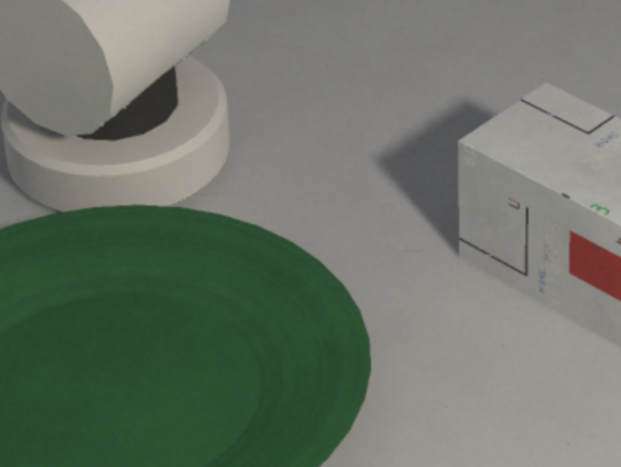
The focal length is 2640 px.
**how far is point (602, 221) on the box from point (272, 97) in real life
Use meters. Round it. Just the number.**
0.3

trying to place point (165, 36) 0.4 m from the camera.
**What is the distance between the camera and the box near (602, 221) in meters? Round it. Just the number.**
1.3

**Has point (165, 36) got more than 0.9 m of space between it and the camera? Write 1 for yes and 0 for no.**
1

